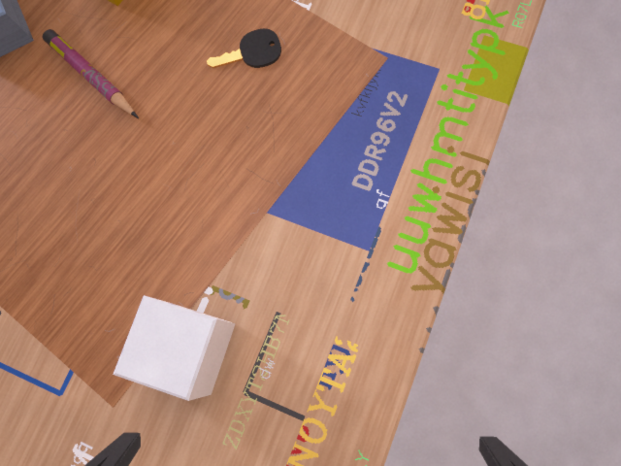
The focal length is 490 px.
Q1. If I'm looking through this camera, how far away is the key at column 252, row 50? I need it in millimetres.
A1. Roughly 338 millimetres.

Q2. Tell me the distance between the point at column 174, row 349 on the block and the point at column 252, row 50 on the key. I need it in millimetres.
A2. Estimated: 206 millimetres.

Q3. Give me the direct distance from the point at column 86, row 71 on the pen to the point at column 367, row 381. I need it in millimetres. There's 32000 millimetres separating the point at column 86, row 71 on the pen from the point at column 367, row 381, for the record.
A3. That 32000 millimetres doesn't fit this picture. I'd estimate 275 millimetres.

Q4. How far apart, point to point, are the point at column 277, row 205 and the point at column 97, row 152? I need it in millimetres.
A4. About 130 millimetres apart.

